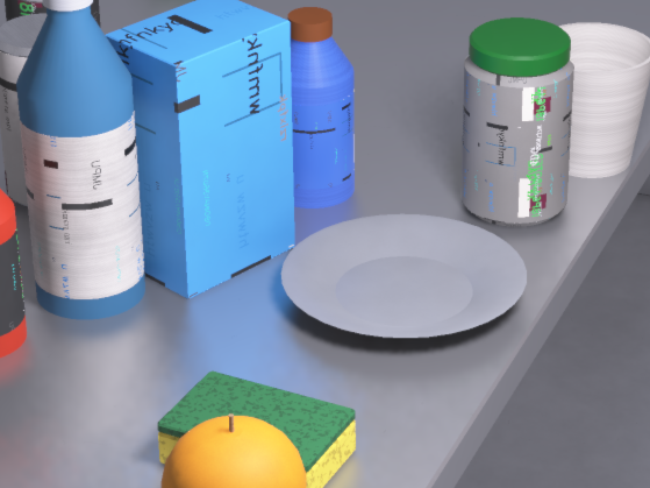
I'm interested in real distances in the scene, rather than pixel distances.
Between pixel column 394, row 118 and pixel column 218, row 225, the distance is 0.27 m.
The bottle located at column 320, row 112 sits 1.44 m from the camera.
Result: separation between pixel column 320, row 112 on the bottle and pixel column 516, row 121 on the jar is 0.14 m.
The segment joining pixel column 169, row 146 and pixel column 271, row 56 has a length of 0.09 m.
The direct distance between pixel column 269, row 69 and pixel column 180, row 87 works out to 0.08 m.
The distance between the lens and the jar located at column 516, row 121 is 1.46 m.
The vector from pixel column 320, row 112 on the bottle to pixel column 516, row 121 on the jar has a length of 0.14 m.
